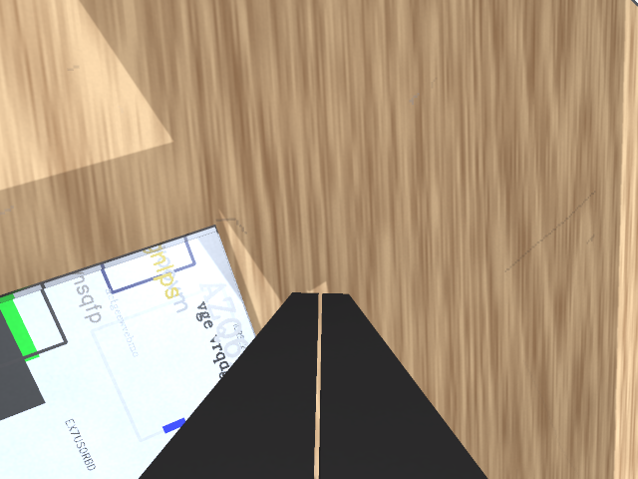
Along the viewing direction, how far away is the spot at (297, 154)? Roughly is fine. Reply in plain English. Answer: It's 4 inches away.
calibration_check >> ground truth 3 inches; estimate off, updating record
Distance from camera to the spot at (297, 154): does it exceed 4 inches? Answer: no
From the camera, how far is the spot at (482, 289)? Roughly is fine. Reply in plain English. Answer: The camera is 4 inches from the spot at (482, 289).
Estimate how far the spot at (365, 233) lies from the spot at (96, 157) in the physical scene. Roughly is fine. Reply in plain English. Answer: 2 inches
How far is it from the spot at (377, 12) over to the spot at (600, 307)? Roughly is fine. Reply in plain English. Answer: It comes to 4 inches.
